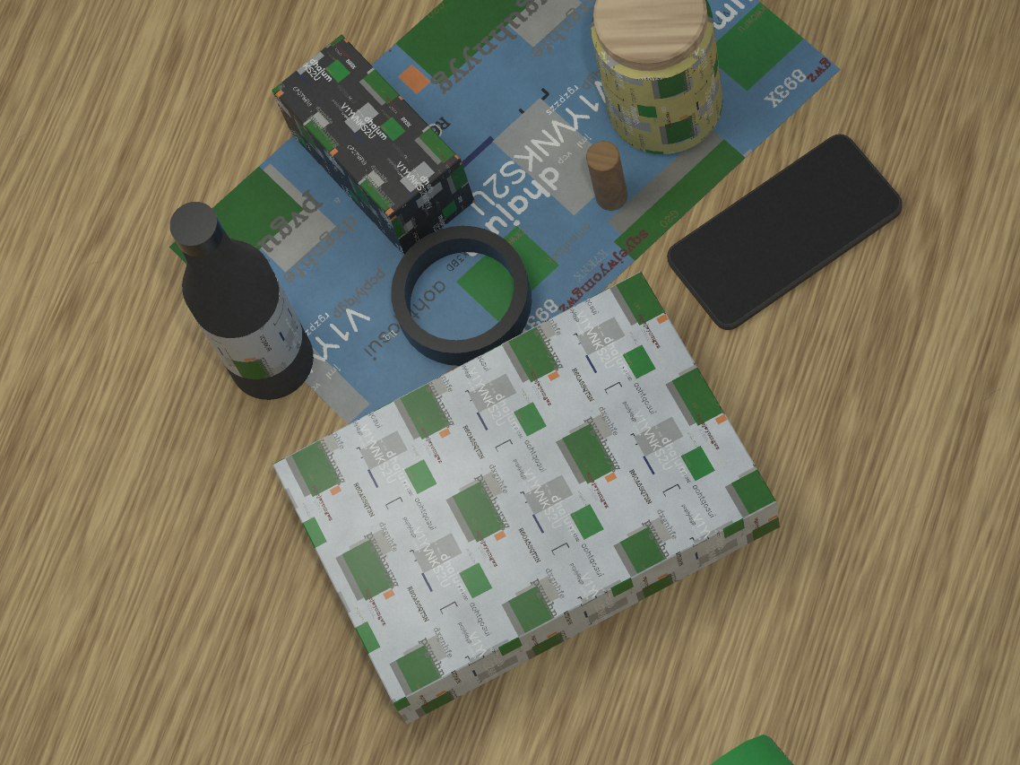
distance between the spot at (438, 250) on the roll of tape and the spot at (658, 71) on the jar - 0.21 meters
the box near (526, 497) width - 0.19 meters
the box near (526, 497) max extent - 0.28 meters
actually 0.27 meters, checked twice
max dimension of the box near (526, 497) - 0.27 meters
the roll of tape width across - 0.09 meters
